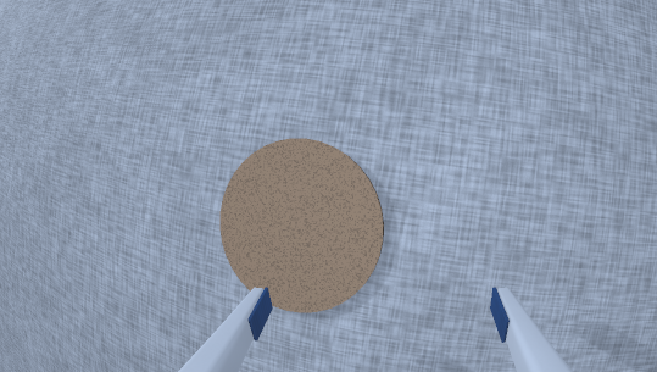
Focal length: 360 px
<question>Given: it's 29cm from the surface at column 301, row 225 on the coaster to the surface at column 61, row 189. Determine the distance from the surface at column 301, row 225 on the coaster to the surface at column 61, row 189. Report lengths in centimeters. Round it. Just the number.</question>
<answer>29</answer>
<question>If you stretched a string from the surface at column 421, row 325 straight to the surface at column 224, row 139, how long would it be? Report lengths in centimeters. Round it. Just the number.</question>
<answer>19</answer>
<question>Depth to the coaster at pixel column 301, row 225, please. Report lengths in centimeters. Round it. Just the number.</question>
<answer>24</answer>
